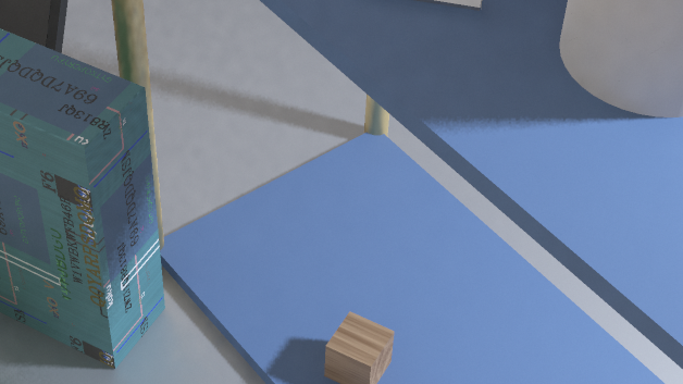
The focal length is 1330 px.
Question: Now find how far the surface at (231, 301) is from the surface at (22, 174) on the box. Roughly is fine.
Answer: ~7 in

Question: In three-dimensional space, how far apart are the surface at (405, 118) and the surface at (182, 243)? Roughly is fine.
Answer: Around 15 in.

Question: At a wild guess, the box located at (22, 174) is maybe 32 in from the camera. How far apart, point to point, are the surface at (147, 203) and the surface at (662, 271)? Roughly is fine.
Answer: 15 in

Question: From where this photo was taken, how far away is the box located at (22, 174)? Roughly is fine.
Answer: It's about 31 in away.

